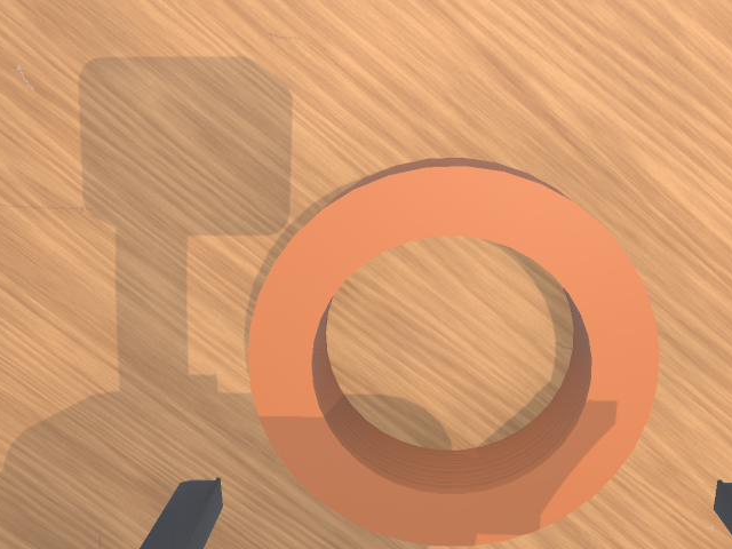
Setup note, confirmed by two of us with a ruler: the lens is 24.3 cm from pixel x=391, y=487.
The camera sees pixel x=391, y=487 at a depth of 24.3 cm.
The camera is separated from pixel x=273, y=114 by 24.2 cm.
